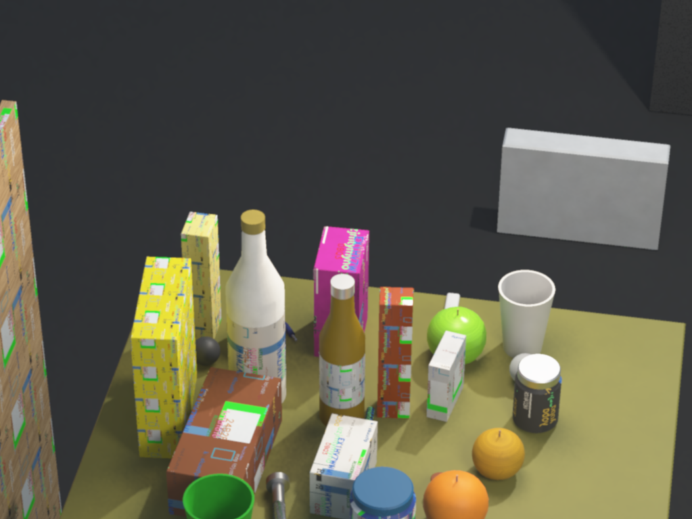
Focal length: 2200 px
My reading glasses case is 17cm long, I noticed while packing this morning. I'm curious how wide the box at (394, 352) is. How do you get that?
Depth ≈ 285.6 cm
Opposite edges: (378, 352), (410, 353)
Size in pixels = √((410 - 378)² + (353 - 352)²) = 32 px
Physical size = depth × size in pixels / focal length = 285.6 × 32 / 2200 = 4.2 cm
